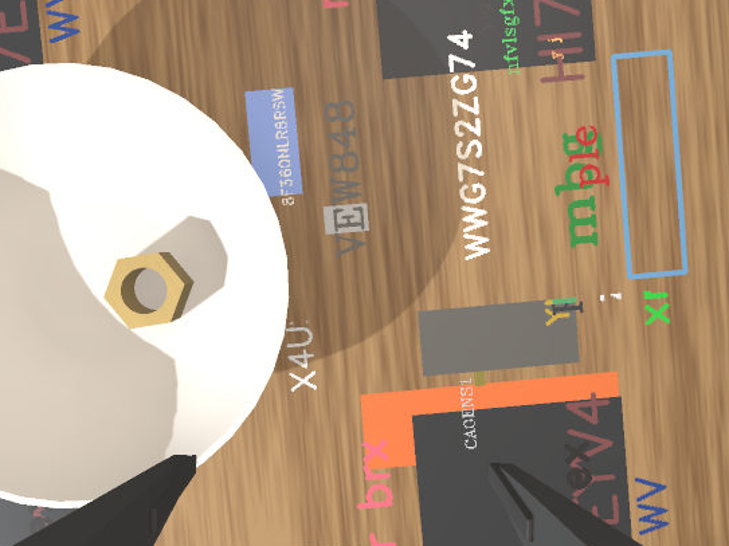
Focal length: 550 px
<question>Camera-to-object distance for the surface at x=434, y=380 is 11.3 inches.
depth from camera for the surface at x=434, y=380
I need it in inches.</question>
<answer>11.3 inches</answer>
